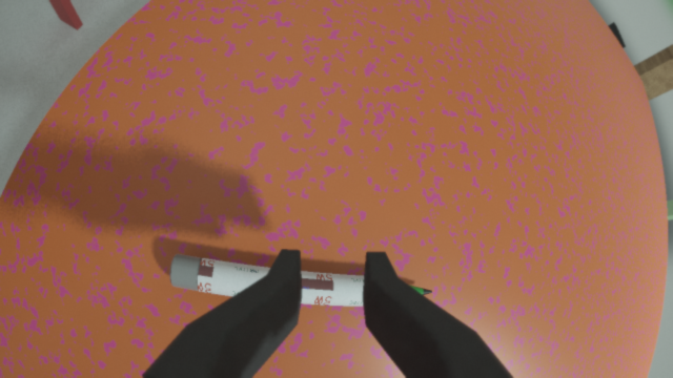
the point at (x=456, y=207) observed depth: 19.2 cm
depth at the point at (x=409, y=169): 18.7 cm
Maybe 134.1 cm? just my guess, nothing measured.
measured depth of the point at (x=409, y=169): 18.7 cm
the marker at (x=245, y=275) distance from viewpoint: 12.9 cm
